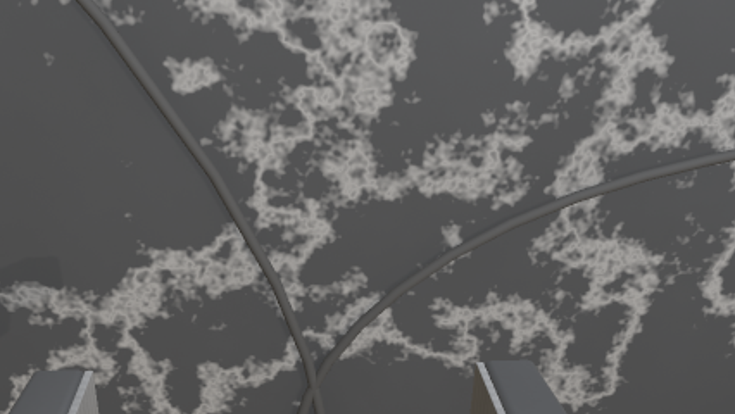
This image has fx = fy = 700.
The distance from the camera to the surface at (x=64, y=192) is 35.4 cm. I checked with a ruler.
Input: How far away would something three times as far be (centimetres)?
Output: 106.2
